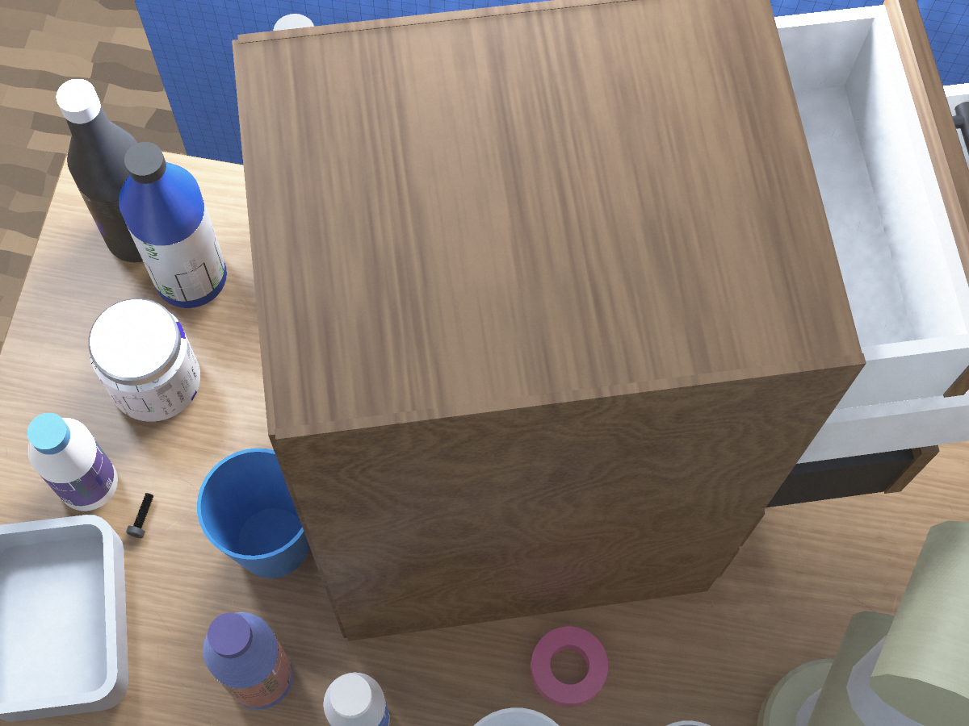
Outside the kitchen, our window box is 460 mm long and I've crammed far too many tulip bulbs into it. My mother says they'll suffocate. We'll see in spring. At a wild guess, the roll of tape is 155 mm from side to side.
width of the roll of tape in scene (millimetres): 62
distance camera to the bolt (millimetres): 1211
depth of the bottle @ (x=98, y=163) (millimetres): 1165
